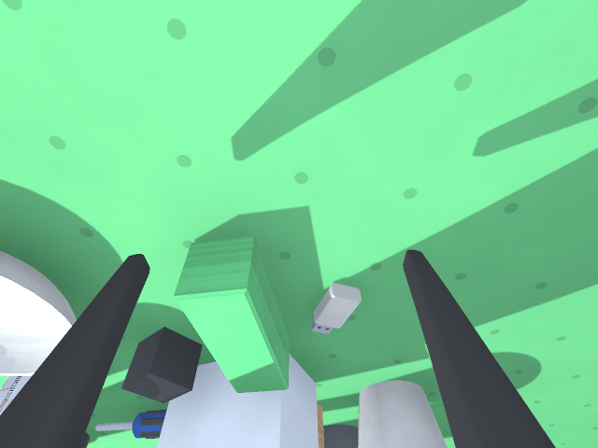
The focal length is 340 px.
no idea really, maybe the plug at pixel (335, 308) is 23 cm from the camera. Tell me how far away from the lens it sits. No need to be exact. 20 cm
